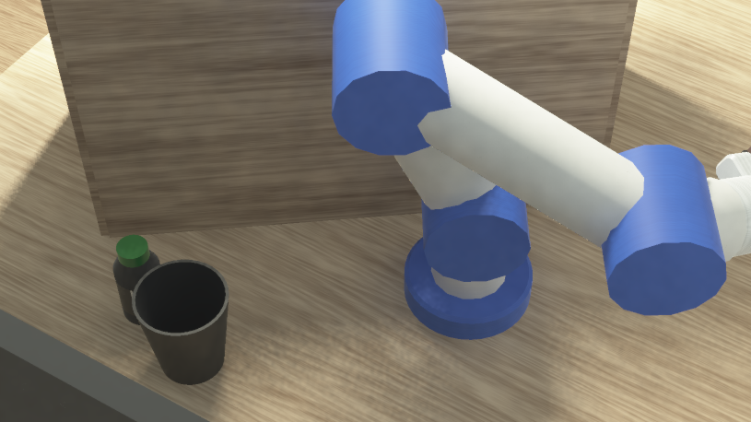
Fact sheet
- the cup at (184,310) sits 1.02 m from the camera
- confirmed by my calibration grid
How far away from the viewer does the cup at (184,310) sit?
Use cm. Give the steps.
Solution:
Depth ~ 102.0 cm (given)
Answer: 102.0 cm
